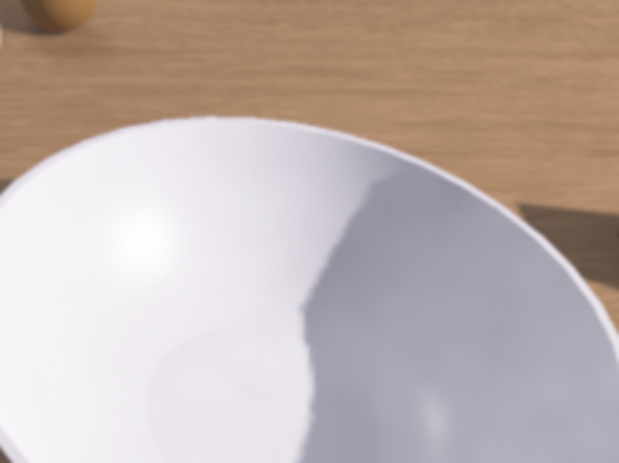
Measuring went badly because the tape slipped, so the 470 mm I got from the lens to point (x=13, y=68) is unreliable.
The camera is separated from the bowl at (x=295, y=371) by 275 mm.
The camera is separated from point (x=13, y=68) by 402 mm.
